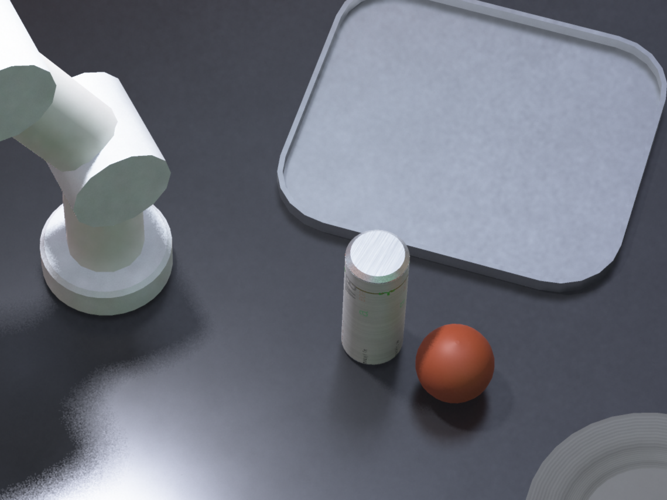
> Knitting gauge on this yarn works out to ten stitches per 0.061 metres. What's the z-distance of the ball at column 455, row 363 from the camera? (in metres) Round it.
Roughly 2.3 metres.
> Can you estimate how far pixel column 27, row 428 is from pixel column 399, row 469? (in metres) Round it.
Roughly 0.3 metres.
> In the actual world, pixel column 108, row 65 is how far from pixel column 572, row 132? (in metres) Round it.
Roughly 0.4 metres.
